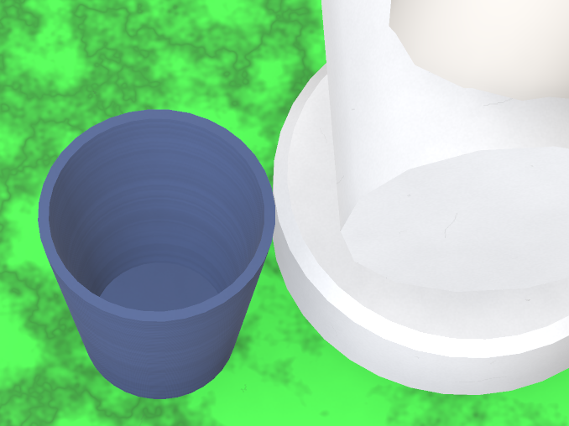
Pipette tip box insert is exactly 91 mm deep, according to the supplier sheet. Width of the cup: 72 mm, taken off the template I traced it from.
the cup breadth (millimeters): 72
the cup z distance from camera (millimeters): 1010
